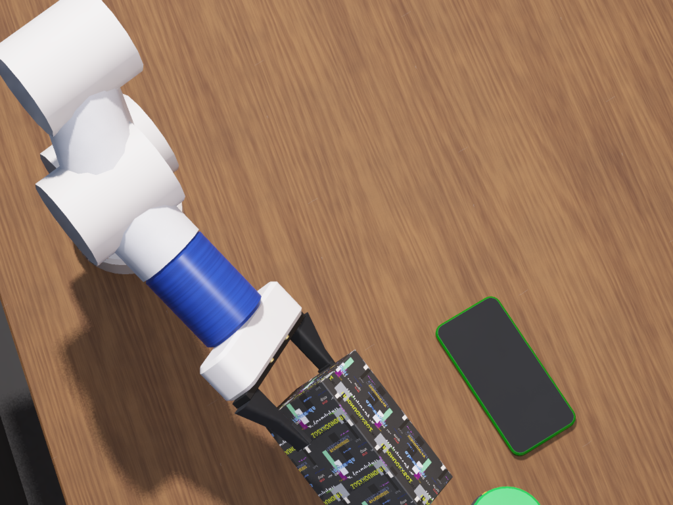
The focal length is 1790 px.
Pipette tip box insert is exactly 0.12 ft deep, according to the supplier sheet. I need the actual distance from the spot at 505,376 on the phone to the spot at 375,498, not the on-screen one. 0.8 ft.
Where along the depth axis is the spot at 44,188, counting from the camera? 4.6 ft.
